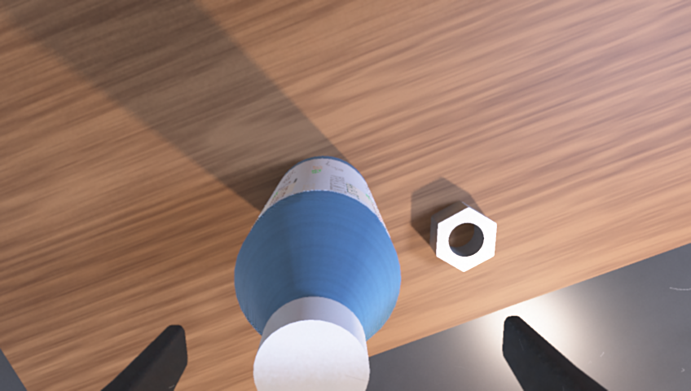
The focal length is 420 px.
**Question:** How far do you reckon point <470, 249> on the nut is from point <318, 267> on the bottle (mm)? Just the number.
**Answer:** 185

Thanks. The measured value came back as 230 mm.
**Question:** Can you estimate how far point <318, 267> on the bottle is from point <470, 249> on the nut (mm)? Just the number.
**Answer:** 230

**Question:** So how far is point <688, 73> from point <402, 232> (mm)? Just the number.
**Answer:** 269

